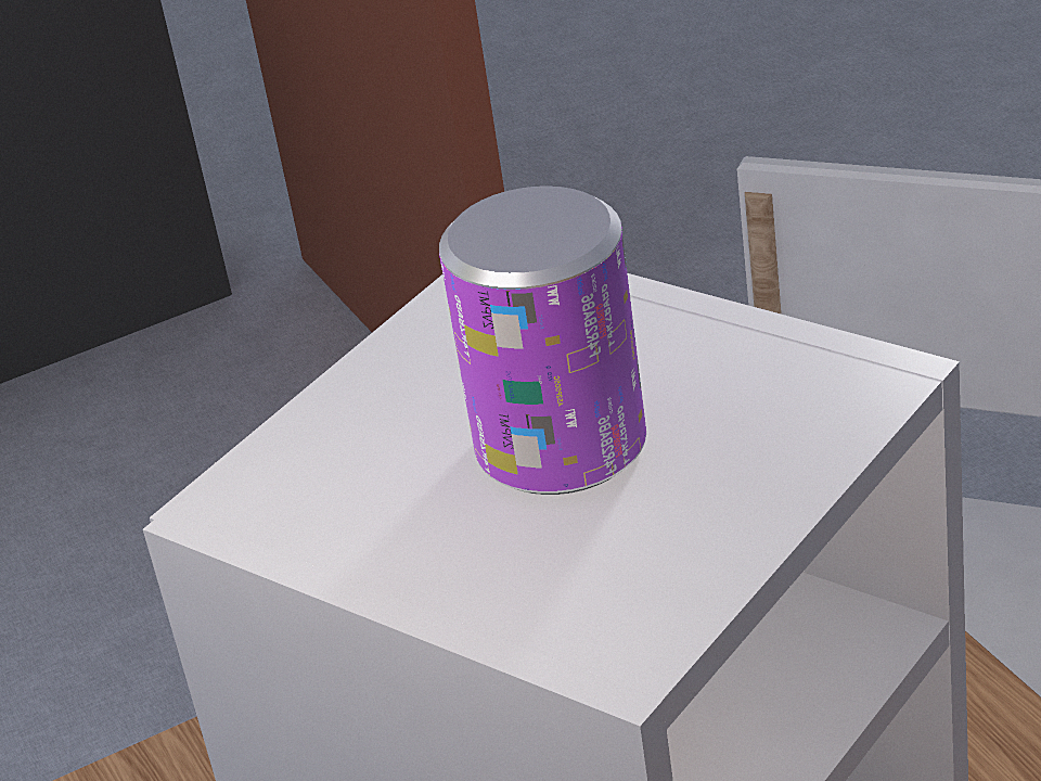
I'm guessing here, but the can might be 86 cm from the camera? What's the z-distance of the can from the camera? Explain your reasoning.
True span ≈ 7.2 cm
Endpoints: (457, 351), (633, 329)
Span in pixels = √((633 - 457)² + (351 - 329)²) = 177 px
Focal length ≈ 2250 px
Depth = focal length × true span / span in pixels = 2250 × 7.2 / 177 = 91.5 cm
